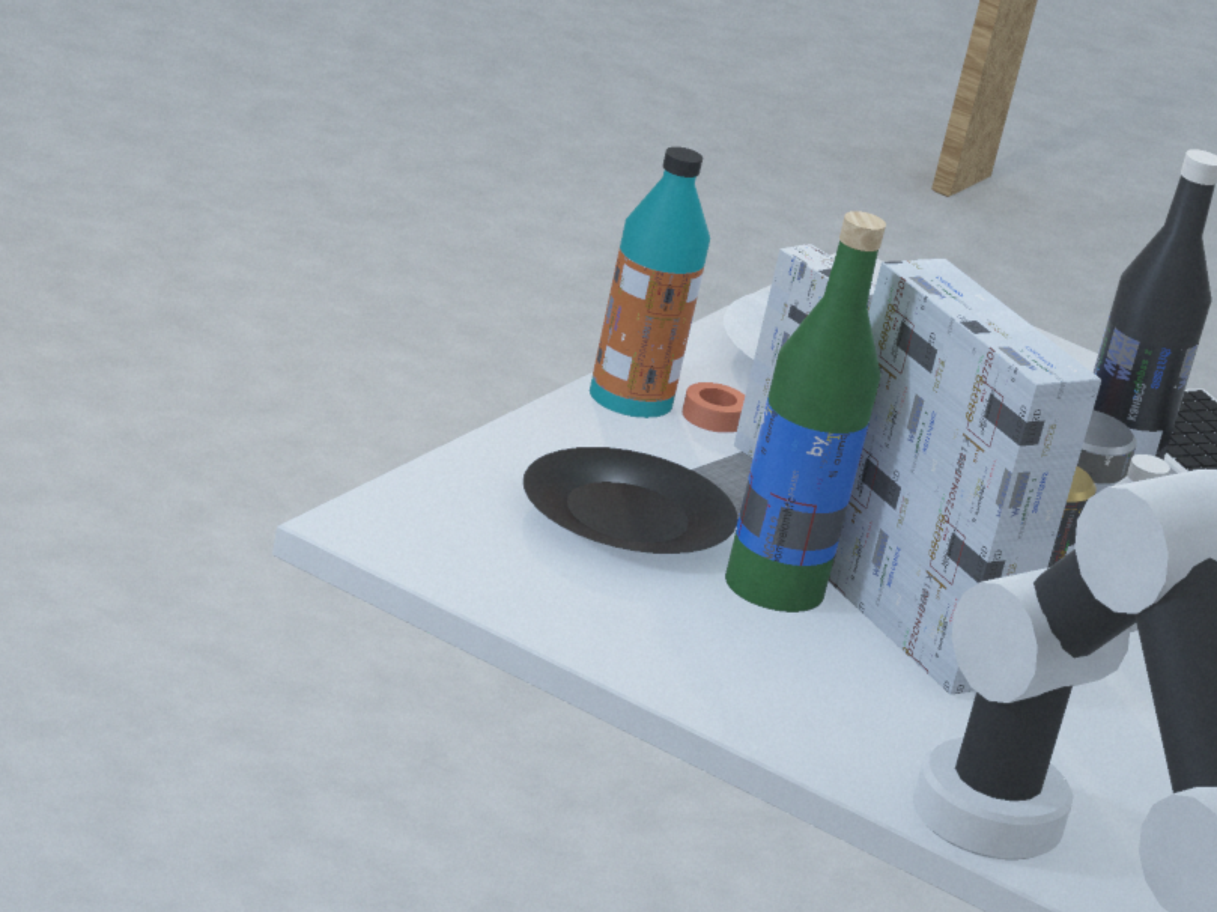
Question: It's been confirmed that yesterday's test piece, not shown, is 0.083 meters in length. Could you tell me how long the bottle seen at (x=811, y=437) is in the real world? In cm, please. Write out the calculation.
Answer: Distance from the camera ≈ 242.0 cm
Edge pixels: (768, 608), (867, 213)
Size in the image = √((867 - 768)² + (608 - 213)²) = 407 px
Focal length ≈ 3360 px
Real size = distance from the camera × size in the image / focal length = 242.0 × 407 / 3360 = 29.3 cm
